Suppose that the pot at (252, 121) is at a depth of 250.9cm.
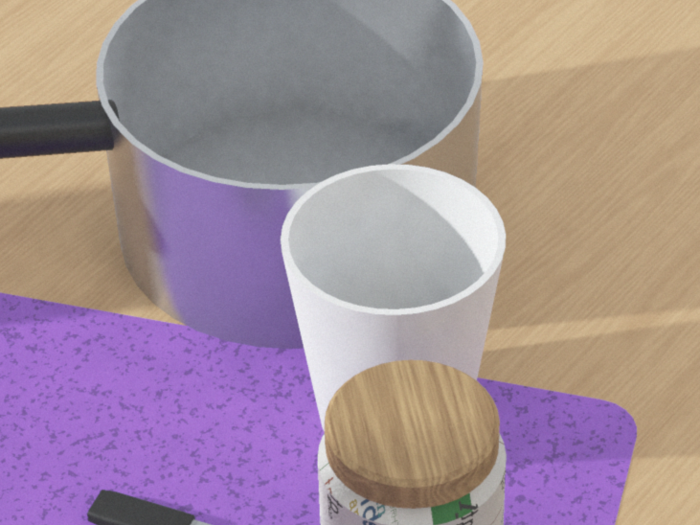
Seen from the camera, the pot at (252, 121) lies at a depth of 250.9cm.
